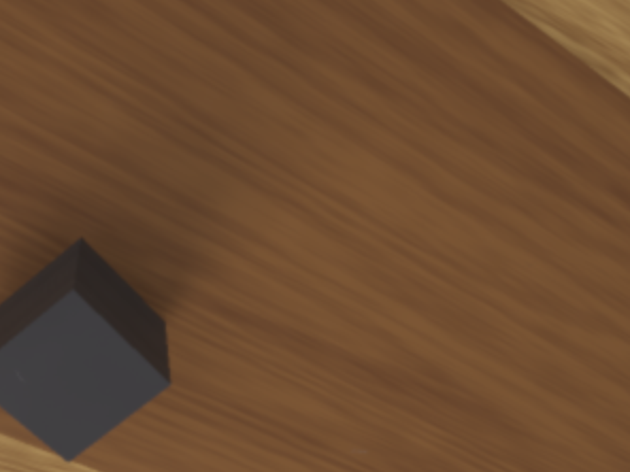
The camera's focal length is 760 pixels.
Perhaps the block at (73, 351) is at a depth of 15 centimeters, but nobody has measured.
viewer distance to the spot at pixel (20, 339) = 20 centimeters
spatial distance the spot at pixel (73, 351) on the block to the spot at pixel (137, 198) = 5.5 centimeters
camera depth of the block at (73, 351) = 20.5 centimeters
